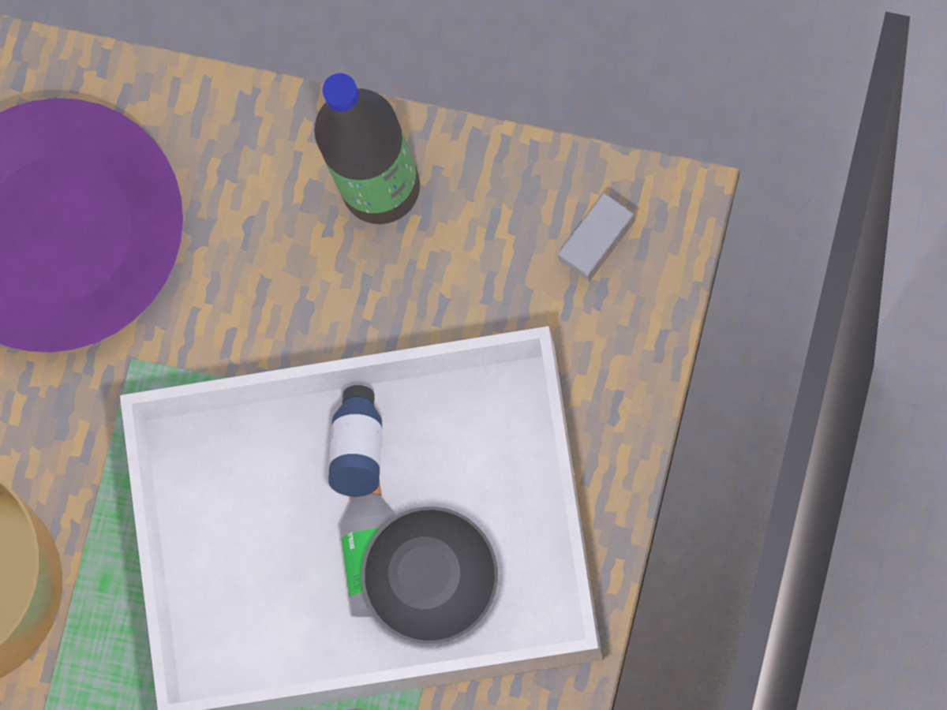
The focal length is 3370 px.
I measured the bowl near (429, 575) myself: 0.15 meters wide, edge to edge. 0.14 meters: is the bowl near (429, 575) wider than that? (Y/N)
Y

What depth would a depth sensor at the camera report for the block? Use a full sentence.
The z-distance from the camera to the block is 3.87 meters.

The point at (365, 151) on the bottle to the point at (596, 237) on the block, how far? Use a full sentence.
Measured point to point, the point at (365, 151) on the bottle and the point at (596, 237) on the block are 0.33 meters apart.

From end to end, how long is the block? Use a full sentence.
The span of the block along its longest direction is 0.09 meters.

